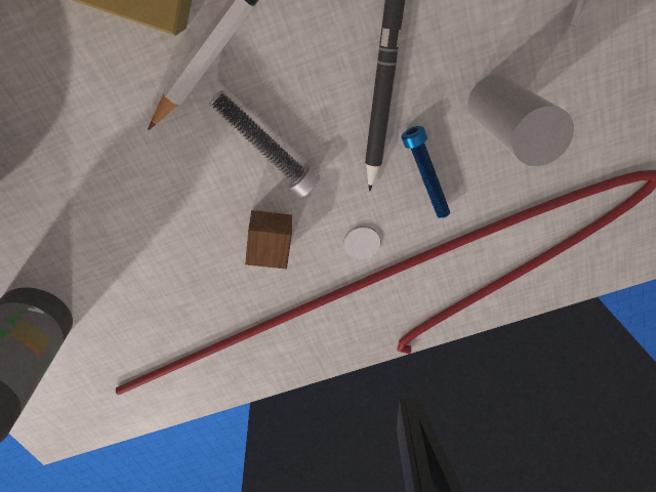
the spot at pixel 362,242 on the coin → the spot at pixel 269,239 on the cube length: 5.8cm
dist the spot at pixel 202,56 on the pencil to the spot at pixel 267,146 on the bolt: 4.9cm
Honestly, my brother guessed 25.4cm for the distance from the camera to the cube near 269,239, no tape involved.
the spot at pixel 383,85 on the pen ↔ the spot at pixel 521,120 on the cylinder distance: 6.8cm
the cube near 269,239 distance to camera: 25.3cm
